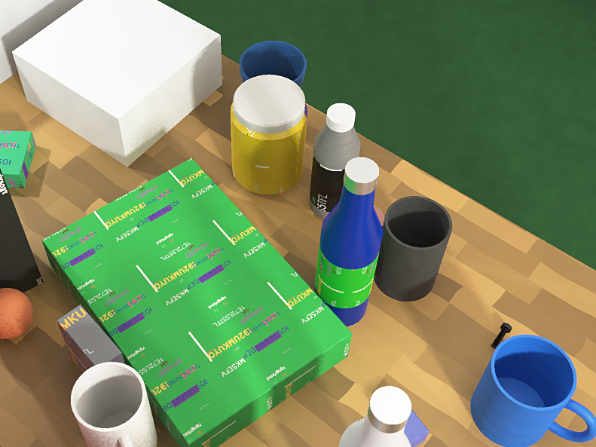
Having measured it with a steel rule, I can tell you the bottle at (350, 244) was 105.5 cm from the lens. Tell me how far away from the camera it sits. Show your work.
Depth = 105.5 cm (your figure)
There's nothing to calculate: the depth is 105.5 cm.
